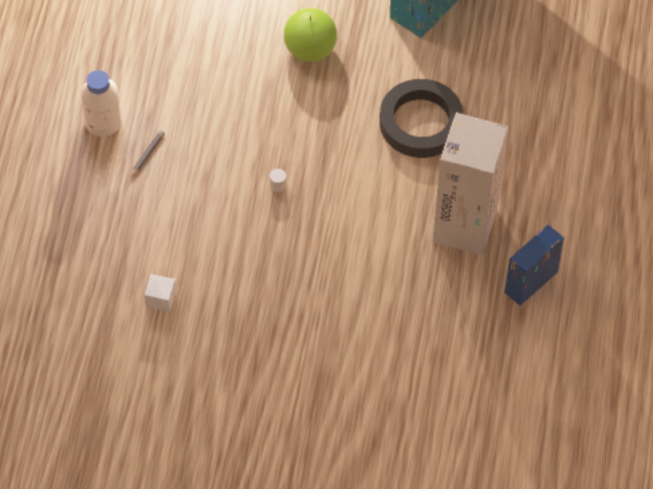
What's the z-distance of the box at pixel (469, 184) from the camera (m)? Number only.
3.01
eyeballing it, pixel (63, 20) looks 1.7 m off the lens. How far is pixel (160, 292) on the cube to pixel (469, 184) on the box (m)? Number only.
0.42
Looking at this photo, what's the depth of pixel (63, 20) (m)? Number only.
3.34
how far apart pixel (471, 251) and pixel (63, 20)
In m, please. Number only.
0.67
